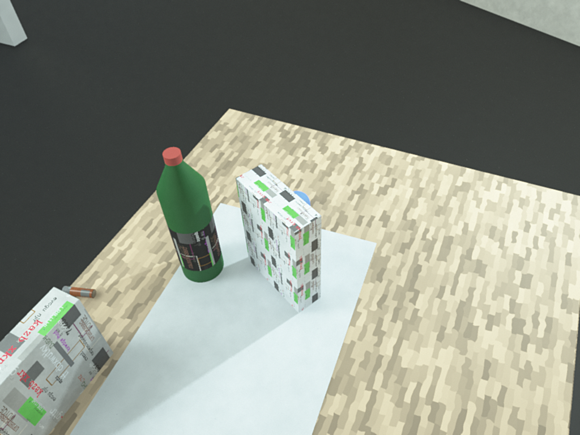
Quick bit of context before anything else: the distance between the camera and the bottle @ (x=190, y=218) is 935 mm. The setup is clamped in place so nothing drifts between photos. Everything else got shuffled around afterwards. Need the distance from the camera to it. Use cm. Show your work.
Distance ≈ 93.5 cm (from the question)
No estimate is needed, so the answer is 93.5 cm.
